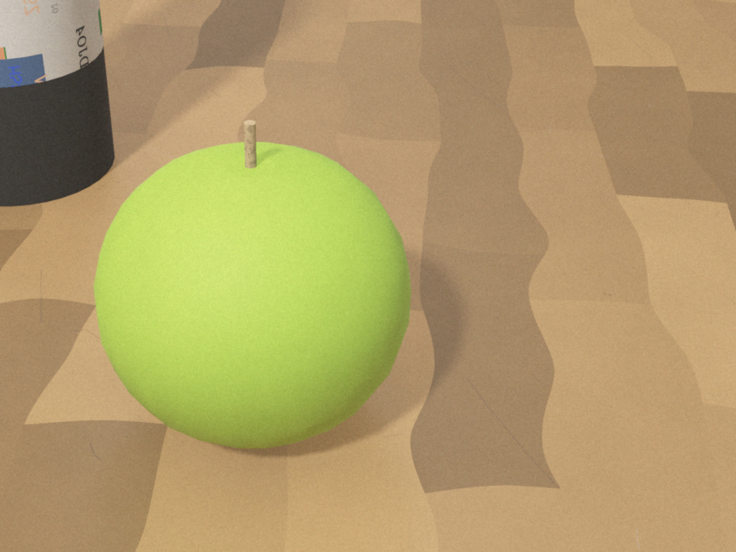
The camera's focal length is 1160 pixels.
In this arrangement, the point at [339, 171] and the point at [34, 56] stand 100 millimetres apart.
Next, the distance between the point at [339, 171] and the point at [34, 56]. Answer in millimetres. 100 millimetres
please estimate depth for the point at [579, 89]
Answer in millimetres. 349 millimetres
